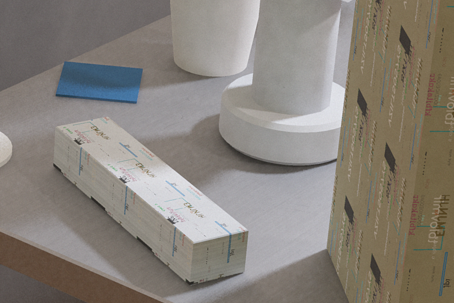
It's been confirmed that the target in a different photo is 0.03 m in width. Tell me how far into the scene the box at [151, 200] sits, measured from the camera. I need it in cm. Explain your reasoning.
Real span ≈ 5.7 cm
Edge pixels: (125, 229), (173, 170)
Span in the image = √((173 − 125)² + (229 − 170)²) = 76 px
Focal length ≈ 2130 px
Depth = focal length × real span / span in the image = 2130 × 5.7 / 76 = 159.8 cm
